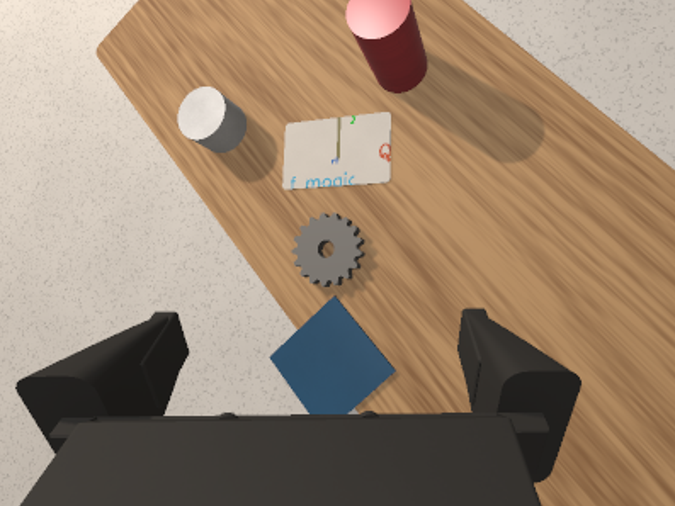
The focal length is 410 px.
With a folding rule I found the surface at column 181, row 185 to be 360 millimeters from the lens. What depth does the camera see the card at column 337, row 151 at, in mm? roughly 309 millimeters
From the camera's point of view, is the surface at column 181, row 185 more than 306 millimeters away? yes
